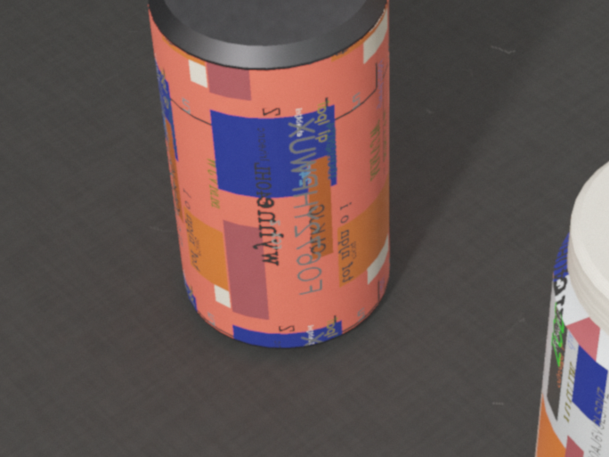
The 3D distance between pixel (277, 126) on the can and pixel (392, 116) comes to 15.1 cm.
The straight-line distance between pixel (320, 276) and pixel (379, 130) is 4.9 cm.
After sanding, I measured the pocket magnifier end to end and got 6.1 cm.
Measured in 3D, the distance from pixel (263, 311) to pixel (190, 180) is 5 cm.
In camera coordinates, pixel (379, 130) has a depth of 49.1 cm.
